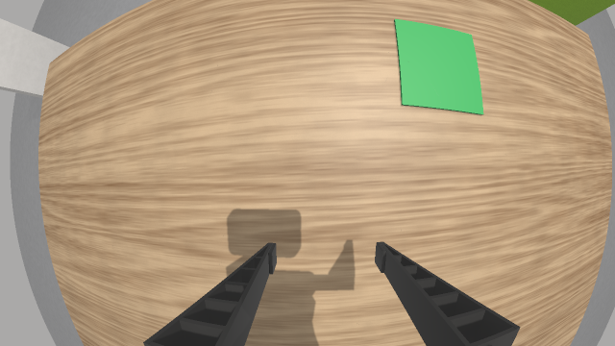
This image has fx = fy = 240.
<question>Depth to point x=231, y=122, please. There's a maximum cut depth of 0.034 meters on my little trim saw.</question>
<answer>0.222 meters</answer>
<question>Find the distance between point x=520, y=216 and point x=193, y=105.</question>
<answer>0.395 meters</answer>
